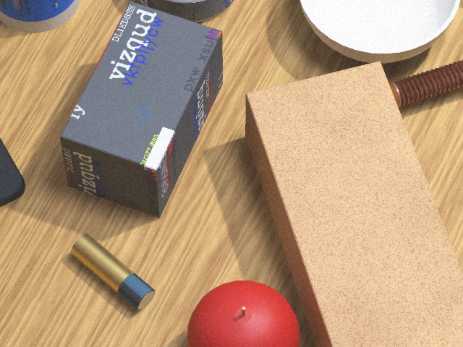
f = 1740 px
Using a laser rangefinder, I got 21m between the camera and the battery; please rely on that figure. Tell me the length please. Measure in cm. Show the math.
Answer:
21m can't be right, so I'll go by the picture.
Distance ~ 120.3 cm
Opposite edges: (77, 241), (149, 302)
Size in pixels = sqrt((149 - 77)**2 + (302 - 241)**2) = 94 px
Actual size = distance * size in pixels / focal length = 120.3 * 94 / 1740 = 6.5 cm
